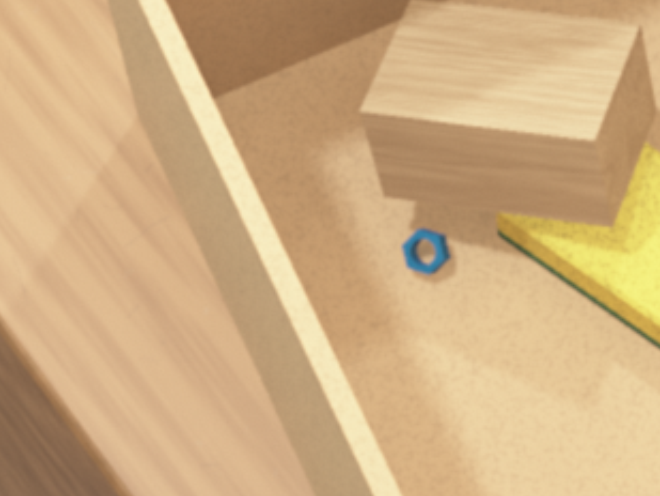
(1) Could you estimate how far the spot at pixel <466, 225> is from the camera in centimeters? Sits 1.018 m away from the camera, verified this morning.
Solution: 101.8
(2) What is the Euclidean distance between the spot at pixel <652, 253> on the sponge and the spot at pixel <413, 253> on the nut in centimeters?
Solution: 7.7
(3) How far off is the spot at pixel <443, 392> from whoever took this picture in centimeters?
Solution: 99.7
